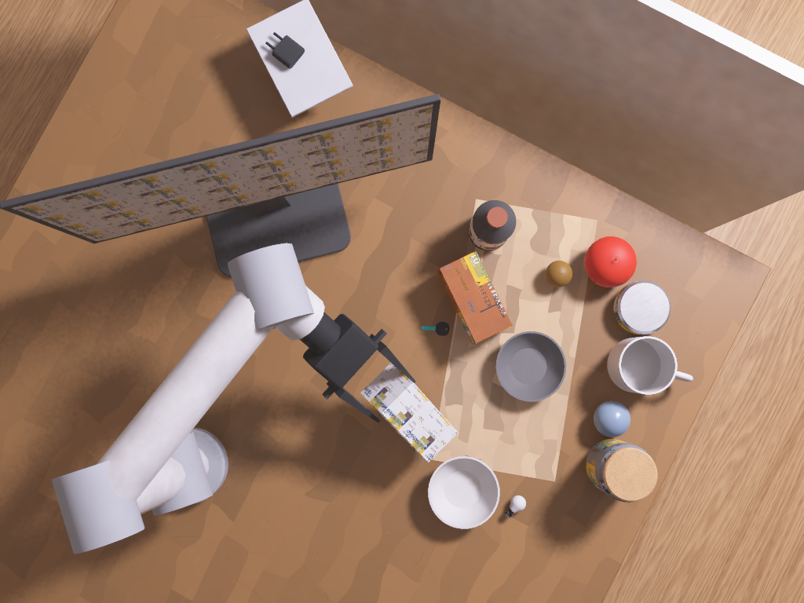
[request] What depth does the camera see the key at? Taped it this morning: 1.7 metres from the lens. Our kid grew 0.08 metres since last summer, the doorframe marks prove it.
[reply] The camera sees the key at a depth of 1.7 metres.
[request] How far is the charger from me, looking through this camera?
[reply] Along the camera's viewing axis, the charger is 1.62 metres out.
